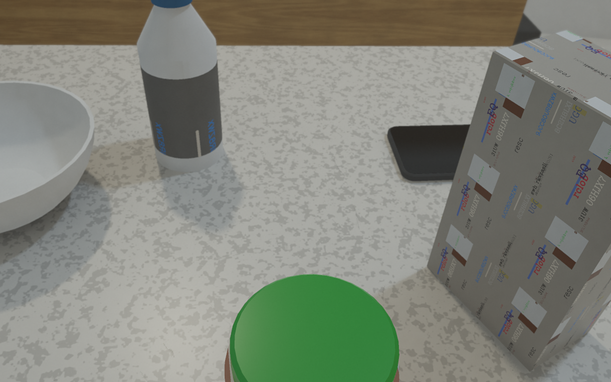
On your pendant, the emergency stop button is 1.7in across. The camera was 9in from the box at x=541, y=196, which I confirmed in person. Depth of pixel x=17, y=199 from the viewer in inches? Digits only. 11
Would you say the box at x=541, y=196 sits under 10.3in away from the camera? Yes.
